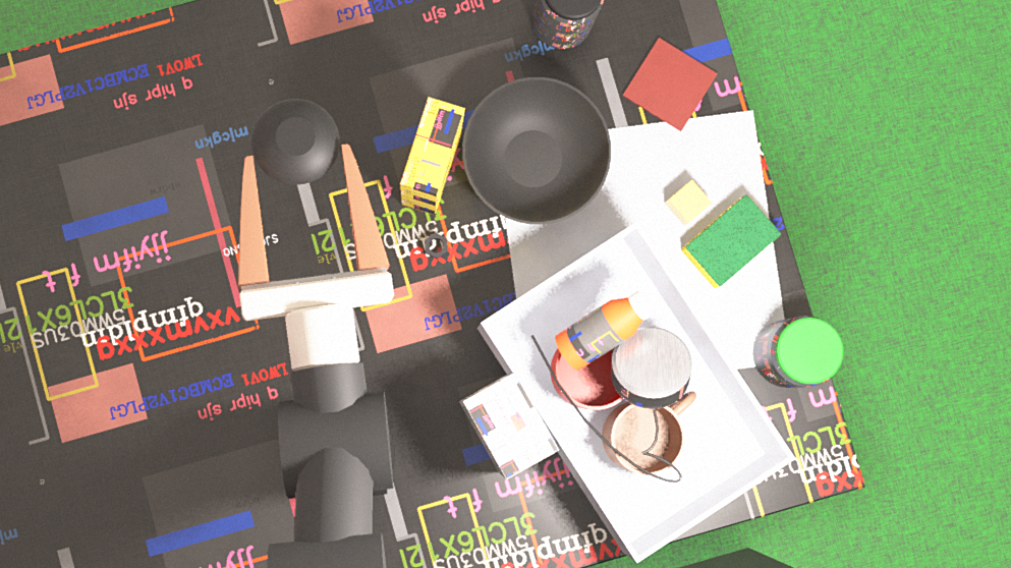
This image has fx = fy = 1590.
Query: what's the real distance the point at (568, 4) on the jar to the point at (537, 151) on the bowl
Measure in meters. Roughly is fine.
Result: 0.2 meters
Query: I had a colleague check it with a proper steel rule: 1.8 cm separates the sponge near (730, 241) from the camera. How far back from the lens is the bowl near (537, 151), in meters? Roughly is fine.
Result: 1.8 meters
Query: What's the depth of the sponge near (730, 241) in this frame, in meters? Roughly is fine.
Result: About 1.8 meters, going by the photo. Is 1.8 cm a typo?
